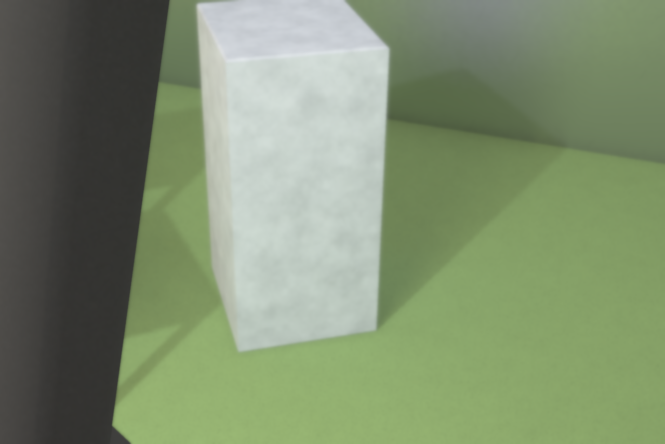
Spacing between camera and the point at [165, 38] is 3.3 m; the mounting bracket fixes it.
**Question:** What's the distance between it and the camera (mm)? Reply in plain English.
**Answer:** That's 3300 mm.

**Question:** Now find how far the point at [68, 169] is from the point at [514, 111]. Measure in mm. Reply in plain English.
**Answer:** 2805 mm

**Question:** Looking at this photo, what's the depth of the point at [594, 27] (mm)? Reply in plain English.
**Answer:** Depth: 2775 mm.

